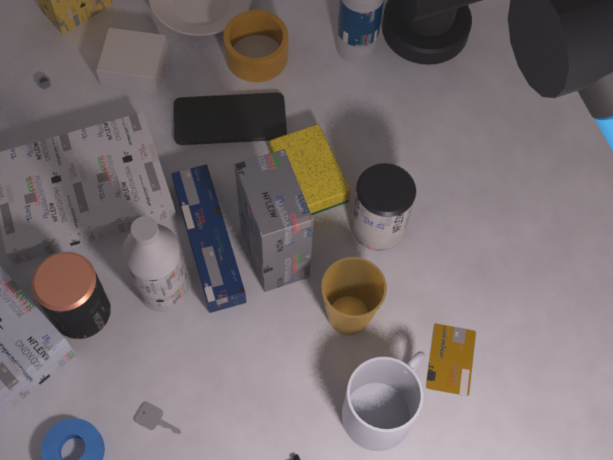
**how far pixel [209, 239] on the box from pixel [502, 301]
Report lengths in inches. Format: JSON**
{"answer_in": 15.2}

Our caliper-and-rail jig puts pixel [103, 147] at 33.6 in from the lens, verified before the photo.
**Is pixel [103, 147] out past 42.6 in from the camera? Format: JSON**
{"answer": false}

